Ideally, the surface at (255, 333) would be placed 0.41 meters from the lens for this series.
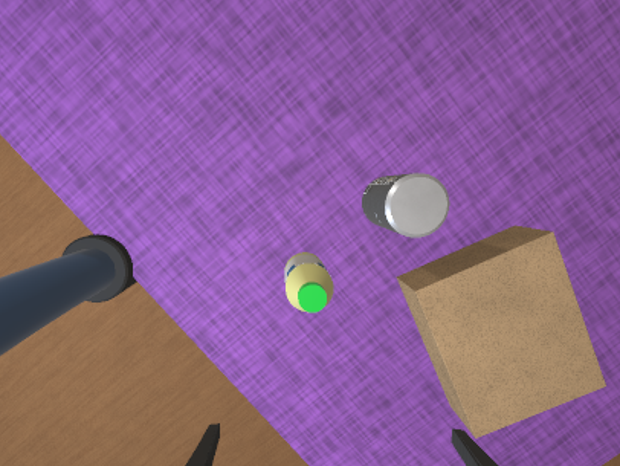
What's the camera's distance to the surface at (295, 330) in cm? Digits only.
53.7
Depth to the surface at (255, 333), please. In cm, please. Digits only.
53.3
